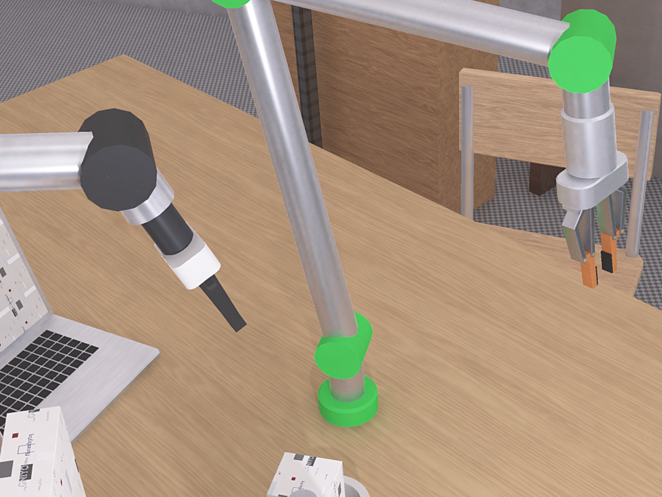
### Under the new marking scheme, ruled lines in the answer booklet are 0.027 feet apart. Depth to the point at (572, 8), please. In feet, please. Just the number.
11.3

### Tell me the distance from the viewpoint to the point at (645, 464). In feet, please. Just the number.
4.8

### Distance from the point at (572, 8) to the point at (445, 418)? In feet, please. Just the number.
7.3

